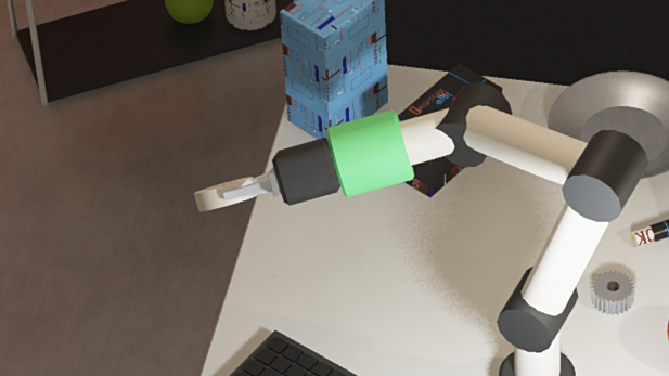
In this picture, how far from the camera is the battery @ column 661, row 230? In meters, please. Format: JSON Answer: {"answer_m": 3.21}
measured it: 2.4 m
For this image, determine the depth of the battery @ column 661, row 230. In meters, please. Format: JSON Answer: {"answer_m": 2.4}
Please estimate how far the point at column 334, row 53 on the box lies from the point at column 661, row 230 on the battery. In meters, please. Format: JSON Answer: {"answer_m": 0.29}
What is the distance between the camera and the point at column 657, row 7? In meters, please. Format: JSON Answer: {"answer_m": 2.81}
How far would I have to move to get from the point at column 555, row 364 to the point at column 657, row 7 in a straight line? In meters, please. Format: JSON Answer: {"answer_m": 0.63}
